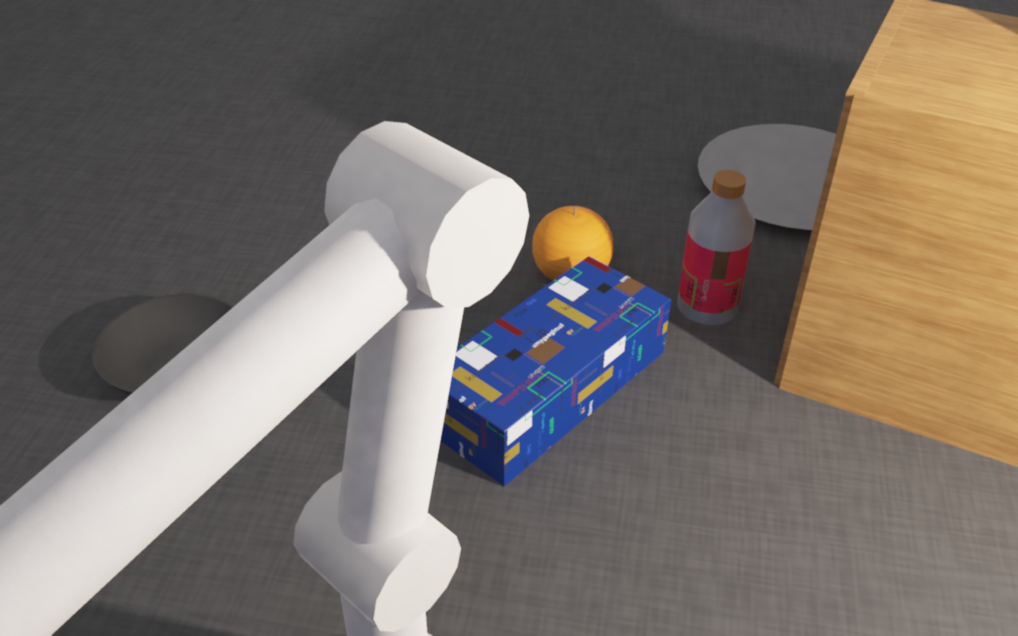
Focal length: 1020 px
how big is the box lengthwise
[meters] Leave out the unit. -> 0.24
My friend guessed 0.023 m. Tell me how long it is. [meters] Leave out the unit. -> 0.24
